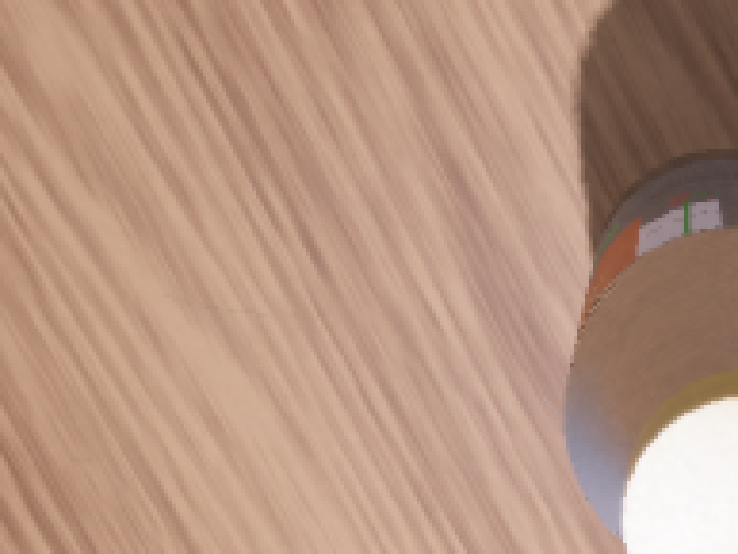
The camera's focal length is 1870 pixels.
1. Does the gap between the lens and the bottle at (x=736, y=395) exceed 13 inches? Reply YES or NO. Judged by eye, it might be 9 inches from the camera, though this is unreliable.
NO
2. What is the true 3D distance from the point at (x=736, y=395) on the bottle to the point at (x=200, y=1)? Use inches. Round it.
In the real scene, the point at (x=736, y=395) on the bottle and the point at (x=200, y=1) are separated by 7 inches, point to point.
